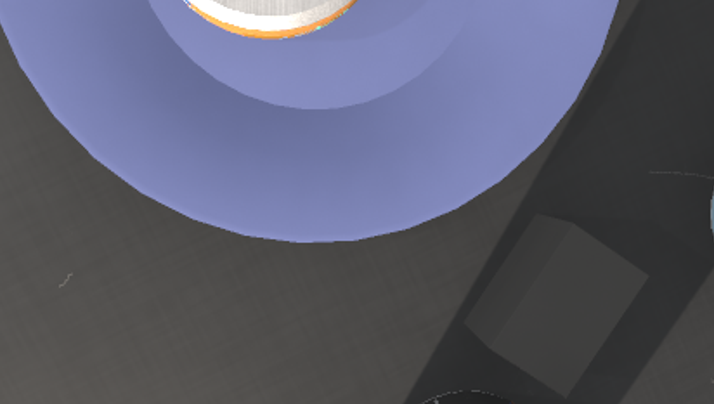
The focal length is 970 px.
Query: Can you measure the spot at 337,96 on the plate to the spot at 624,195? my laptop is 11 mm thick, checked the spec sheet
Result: 120 mm.
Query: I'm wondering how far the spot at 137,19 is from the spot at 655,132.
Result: 201 mm.
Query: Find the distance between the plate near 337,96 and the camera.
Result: 367 mm.
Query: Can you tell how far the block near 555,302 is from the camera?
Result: 329 mm.
